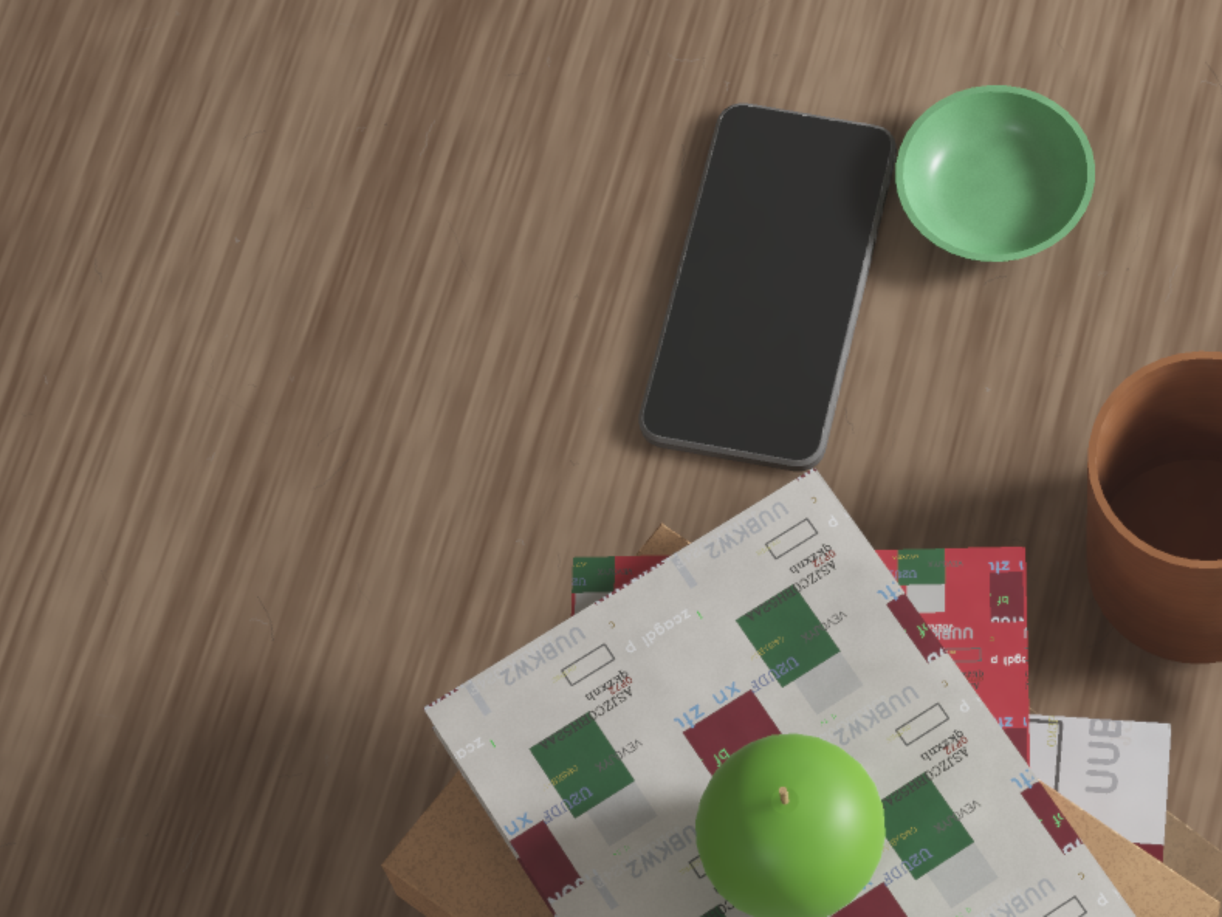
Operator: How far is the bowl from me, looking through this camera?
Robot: Around 5.1 ft
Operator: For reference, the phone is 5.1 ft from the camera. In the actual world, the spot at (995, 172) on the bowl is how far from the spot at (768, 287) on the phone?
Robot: Around 0.3 ft
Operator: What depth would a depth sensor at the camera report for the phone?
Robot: 5.1 ft
